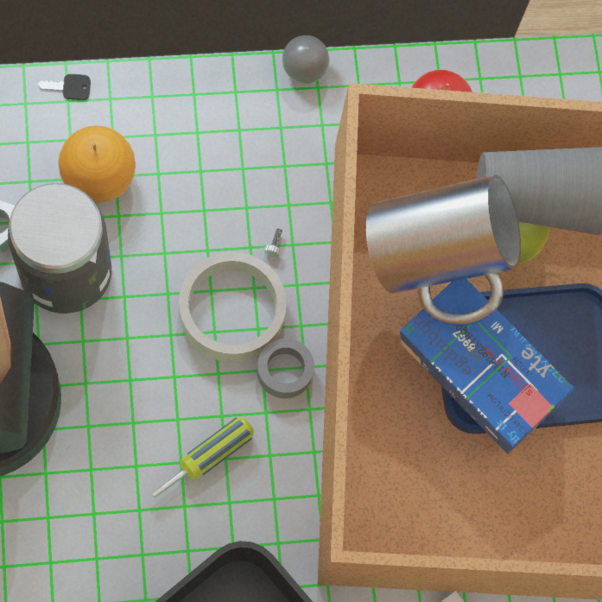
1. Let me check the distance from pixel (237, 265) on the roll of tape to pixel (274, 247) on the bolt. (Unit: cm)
3.6 centimetres
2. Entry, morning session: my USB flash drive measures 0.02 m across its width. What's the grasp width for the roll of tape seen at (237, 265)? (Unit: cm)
9.1 centimetres
